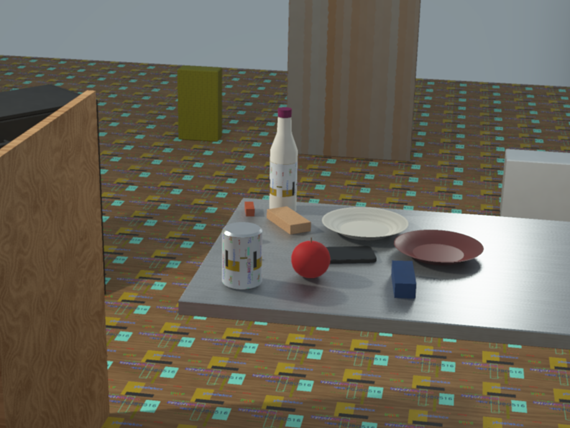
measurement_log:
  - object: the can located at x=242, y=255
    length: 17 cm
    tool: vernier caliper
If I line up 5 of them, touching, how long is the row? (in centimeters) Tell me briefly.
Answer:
That would be 85 cm.
